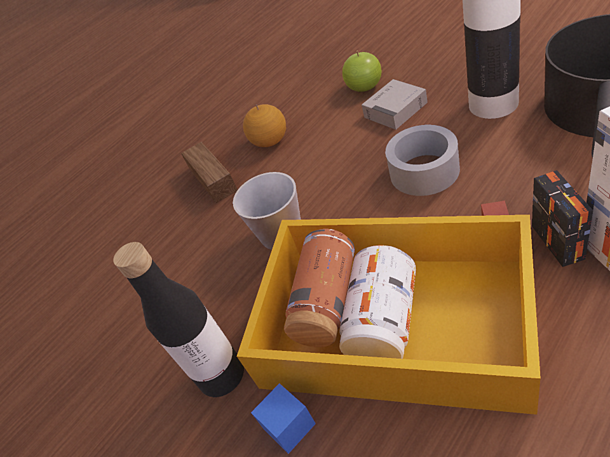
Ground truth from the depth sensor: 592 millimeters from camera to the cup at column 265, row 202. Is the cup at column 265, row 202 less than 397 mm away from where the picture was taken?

No.

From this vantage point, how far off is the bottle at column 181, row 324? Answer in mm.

Roughly 403 mm.

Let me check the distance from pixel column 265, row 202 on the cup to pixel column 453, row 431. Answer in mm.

Roughly 303 mm.

